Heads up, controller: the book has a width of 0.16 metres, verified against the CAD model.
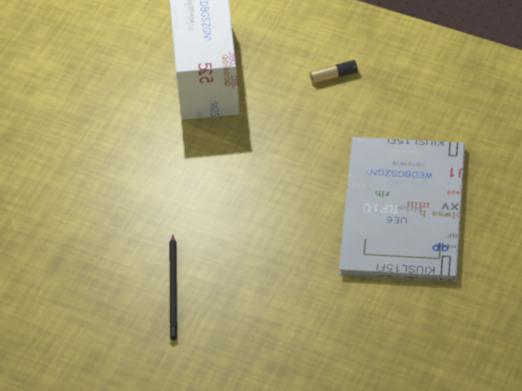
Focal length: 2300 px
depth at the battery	3.37 metres
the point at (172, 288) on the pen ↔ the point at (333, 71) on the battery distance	0.44 metres
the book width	0.16 metres
